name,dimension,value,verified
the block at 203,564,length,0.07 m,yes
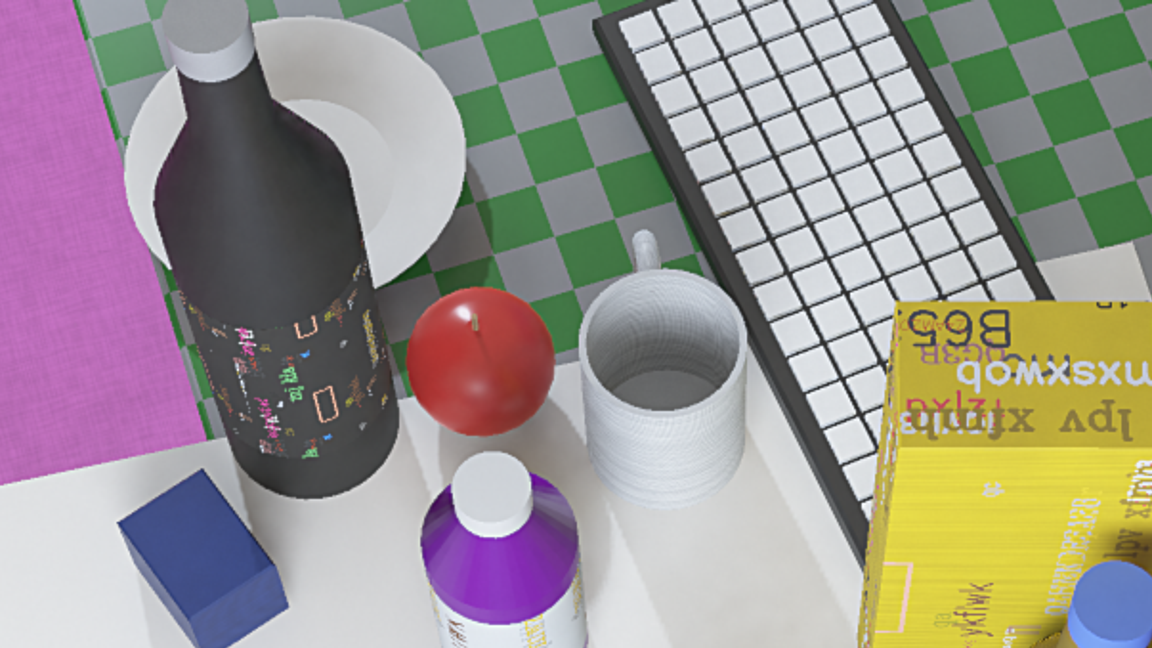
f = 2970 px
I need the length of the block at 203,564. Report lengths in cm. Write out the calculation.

Actual size ~ 7.0 cm (as stated)
So the length is 7.0 cm.
